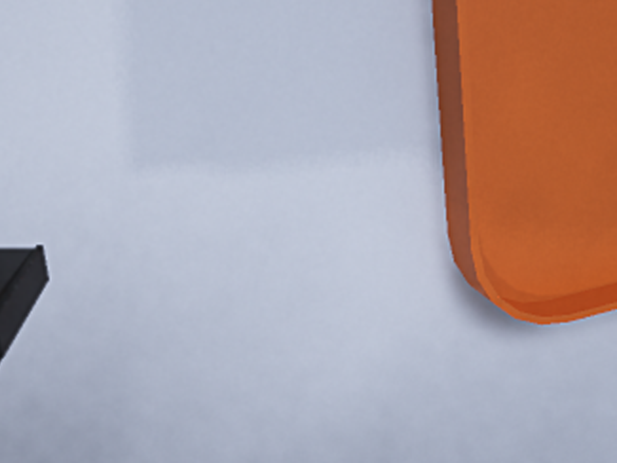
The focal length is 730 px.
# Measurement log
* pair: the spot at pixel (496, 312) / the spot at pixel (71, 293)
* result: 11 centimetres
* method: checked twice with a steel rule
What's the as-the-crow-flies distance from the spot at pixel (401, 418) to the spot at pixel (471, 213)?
Straight line: 6.3 centimetres.
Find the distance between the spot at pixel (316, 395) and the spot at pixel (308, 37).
9.1 centimetres
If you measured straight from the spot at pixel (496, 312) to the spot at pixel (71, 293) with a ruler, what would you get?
The answer is 11 centimetres.
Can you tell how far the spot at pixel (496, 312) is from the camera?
19.9 centimetres from the camera.
